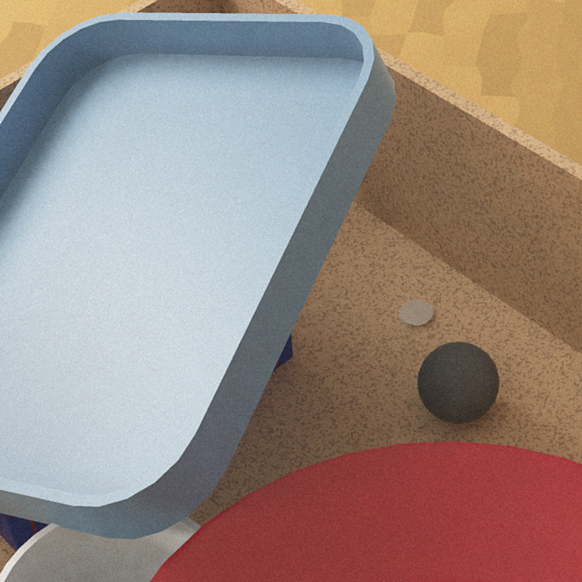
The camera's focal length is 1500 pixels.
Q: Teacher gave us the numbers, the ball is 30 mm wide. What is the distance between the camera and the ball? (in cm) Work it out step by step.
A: Physical size ~ 3.0 cm, as given
Endpoints: (417, 382), (498, 382)
Size in the image = 498 - 417 = 81 px
Distance from the camera = focal length * physical size / size in the image = 1500 * 3.0 / 81 = 55.6 cm
